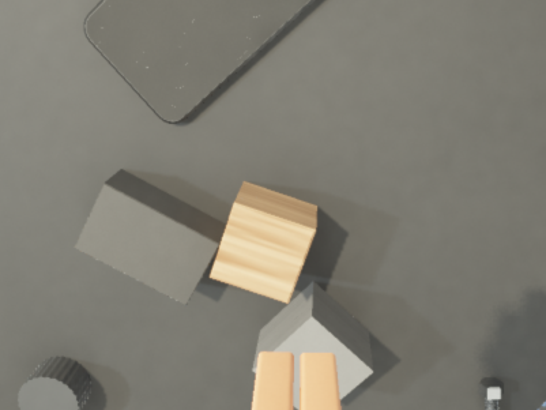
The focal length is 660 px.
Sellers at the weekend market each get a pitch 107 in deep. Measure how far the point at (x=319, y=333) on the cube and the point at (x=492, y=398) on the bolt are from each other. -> ~4.7 in.
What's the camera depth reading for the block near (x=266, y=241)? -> ~12.8 in.
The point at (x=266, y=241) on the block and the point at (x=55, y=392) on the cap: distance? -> ~6.5 in.
